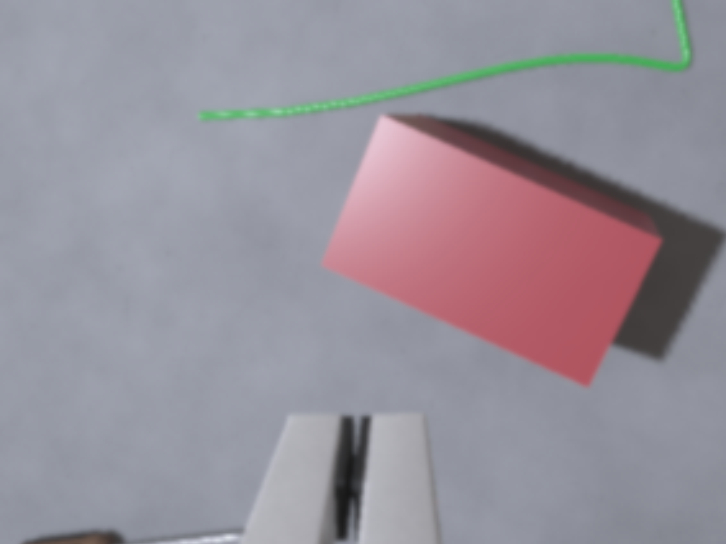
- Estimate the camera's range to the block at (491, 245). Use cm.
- 31 cm
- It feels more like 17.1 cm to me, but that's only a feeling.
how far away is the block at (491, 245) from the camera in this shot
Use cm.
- 31 cm
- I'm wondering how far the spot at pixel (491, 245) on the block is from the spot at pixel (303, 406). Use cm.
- 13.7 cm
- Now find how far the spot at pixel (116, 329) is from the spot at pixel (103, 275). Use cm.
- 2.4 cm
